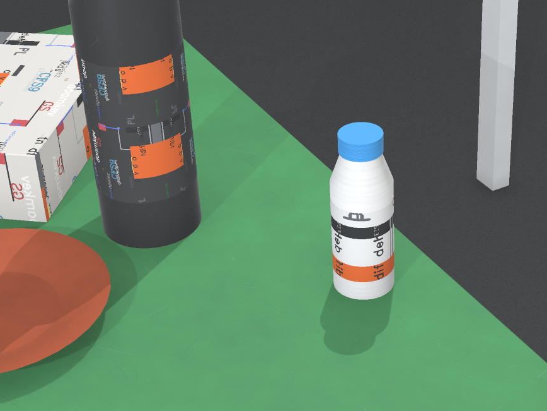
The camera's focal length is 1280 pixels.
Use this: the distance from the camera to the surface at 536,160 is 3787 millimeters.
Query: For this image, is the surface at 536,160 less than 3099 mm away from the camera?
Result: no
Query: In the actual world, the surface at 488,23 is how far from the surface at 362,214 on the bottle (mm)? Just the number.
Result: 2354
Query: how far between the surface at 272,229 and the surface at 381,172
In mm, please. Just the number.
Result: 205
